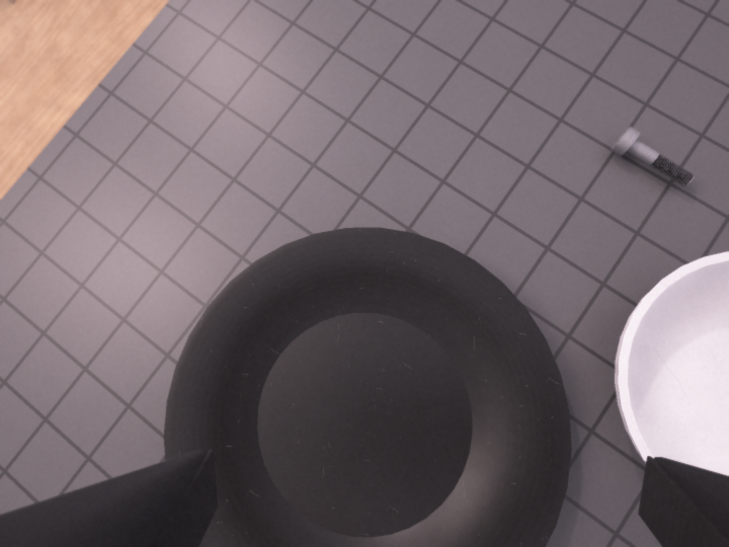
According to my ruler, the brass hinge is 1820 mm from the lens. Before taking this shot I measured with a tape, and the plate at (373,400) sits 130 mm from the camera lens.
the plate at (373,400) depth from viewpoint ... 130 mm.
